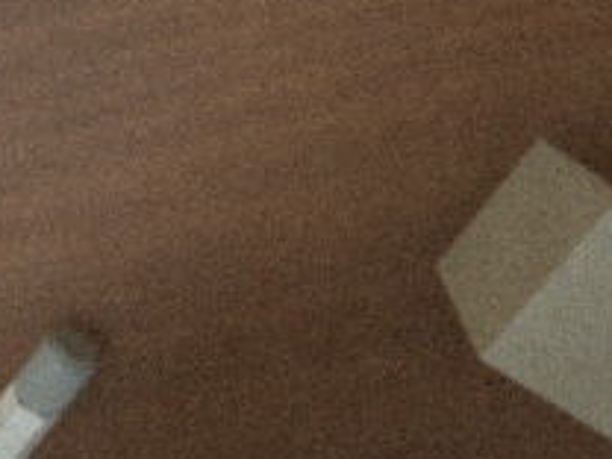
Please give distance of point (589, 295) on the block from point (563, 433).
About 51mm.
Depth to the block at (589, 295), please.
About 116mm.
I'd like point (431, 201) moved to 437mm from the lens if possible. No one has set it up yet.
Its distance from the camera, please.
About 138mm.
